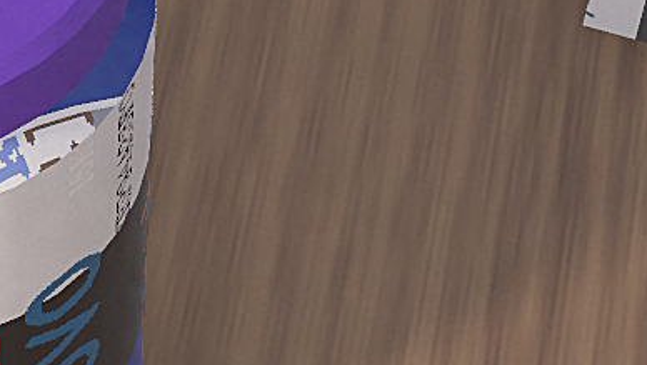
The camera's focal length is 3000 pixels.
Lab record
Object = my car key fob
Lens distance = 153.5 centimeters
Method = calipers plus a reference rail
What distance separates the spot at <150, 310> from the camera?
It's 47.9 centimeters away.
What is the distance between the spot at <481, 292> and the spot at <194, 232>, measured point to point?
4.7 centimeters
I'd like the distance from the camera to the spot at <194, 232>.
Approximately 48.8 centimeters.
